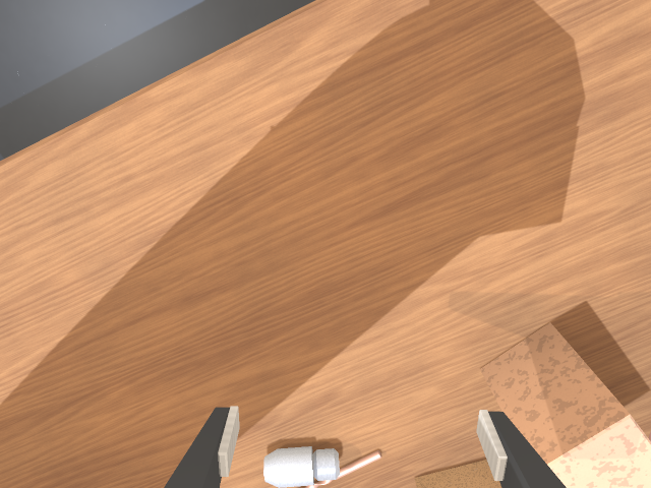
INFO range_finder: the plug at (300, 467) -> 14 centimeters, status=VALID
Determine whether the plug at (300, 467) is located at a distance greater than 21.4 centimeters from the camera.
No
